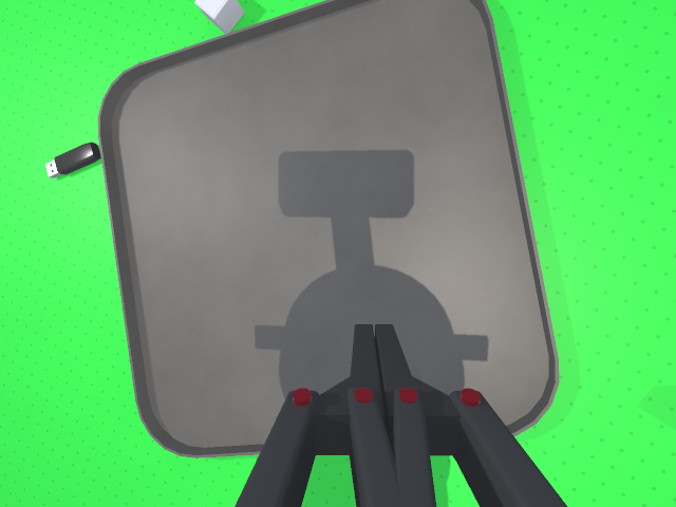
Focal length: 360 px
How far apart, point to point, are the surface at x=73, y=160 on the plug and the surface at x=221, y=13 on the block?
166 millimetres
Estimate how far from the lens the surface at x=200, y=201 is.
275 millimetres
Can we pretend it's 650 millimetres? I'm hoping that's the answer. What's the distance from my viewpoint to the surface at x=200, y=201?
275 millimetres
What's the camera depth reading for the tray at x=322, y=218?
254 millimetres
